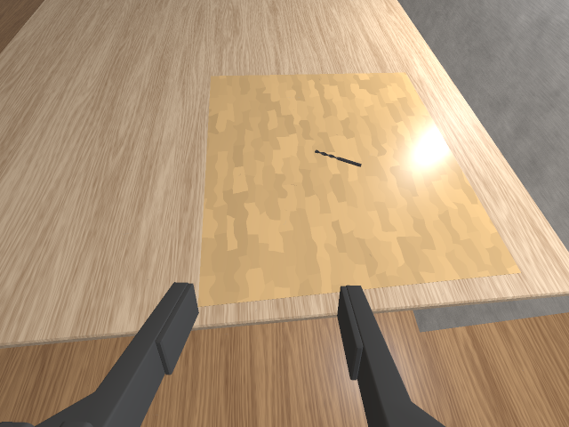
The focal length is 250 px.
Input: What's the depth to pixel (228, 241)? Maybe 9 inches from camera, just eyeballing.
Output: Estimated at 11 inches.
